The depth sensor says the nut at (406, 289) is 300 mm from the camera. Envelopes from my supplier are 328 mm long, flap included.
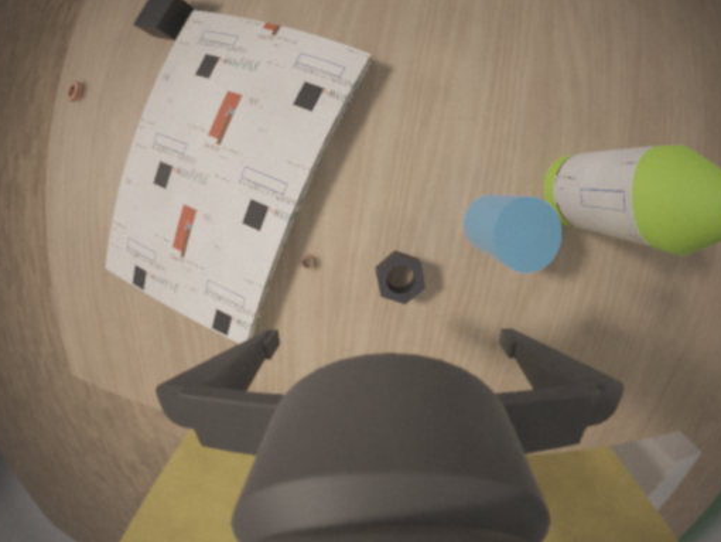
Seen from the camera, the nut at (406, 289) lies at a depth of 300 mm.
